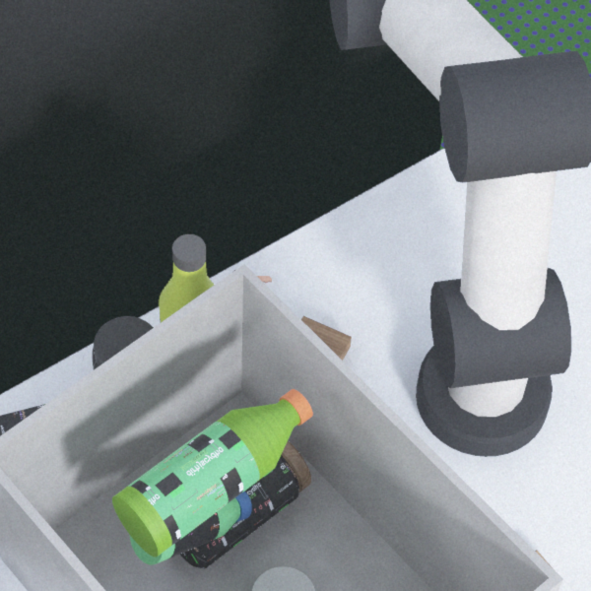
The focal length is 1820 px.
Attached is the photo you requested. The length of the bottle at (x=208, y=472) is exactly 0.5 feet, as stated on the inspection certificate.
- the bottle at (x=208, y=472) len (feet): 0.5
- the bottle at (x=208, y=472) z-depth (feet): 4
